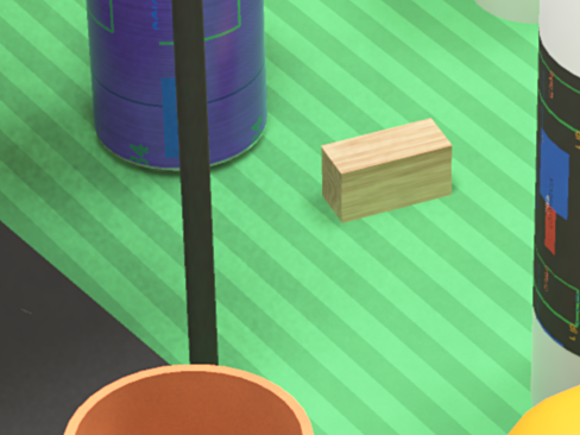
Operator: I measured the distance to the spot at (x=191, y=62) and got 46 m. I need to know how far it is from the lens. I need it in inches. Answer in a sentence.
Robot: About 45.9 inches, going by the photo. Is 46 m a typo?
